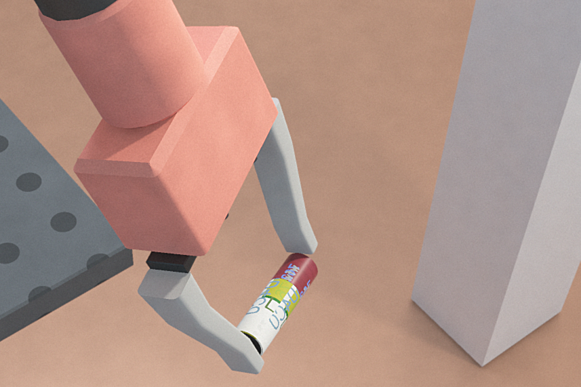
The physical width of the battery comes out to 18 mm.
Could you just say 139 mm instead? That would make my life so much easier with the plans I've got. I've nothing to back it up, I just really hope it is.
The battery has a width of 18 mm.
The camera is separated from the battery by 609 mm.
